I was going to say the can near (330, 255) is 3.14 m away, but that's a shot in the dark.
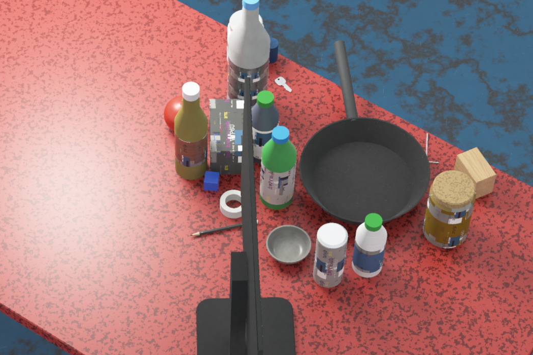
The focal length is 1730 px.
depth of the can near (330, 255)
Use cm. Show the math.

True size ≈ 5.1 cm
Edge pixels: (315, 253), (344, 256)
Apparent size = √((344 - 315)² + (256 - 253)²) = 29 px
Distance = focal length × true size / apparent size = 1730 × 5.1 / 29 = 304.2 cm
